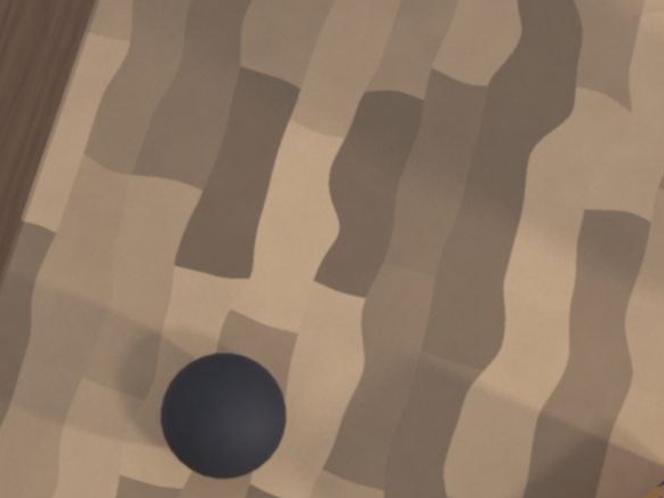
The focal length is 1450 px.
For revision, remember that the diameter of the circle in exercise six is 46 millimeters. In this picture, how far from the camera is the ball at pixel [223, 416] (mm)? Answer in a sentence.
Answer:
The camera is 439 mm from the ball at pixel [223, 416].
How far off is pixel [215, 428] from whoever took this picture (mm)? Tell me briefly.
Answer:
439 mm, roughly.
